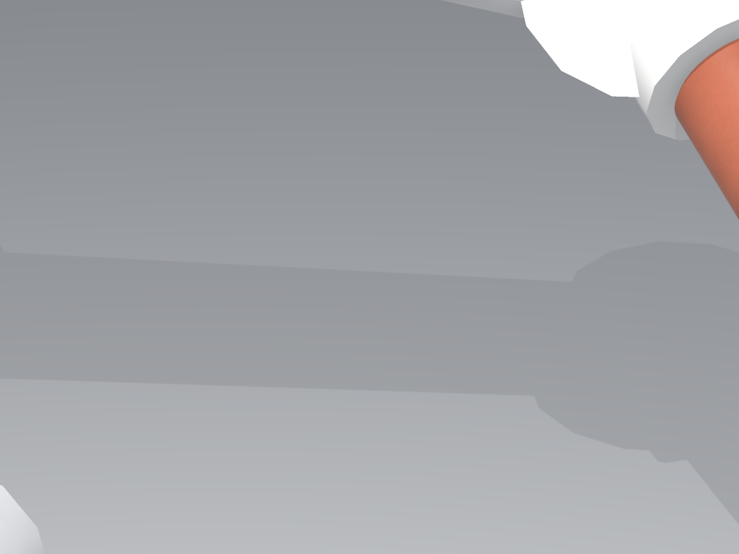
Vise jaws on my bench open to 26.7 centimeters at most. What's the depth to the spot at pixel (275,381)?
Roughly 150.4 centimeters.
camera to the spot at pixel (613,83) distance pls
Roughly 87.1 centimeters.
